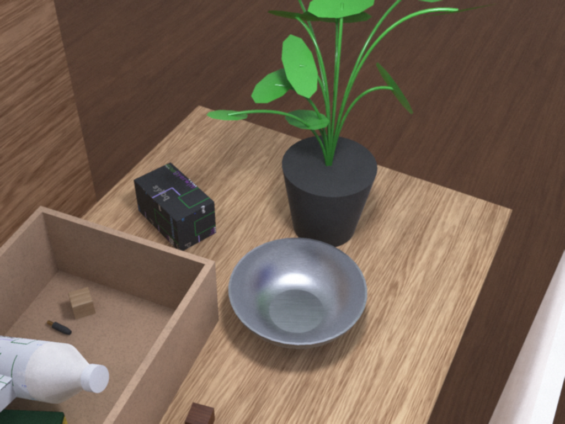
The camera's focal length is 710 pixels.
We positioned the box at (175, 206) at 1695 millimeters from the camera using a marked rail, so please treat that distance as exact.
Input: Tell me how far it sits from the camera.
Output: 1695 millimeters
